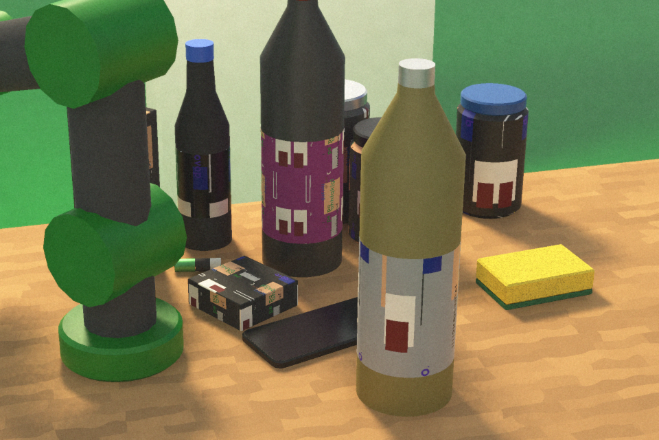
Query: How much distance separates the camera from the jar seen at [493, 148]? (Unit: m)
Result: 1.504 m.
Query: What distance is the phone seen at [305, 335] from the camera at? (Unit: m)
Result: 1.271 m.
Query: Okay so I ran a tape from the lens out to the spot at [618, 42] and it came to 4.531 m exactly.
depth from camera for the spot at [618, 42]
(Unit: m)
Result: 4.531 m.
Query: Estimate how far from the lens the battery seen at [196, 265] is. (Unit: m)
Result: 1.403 m.
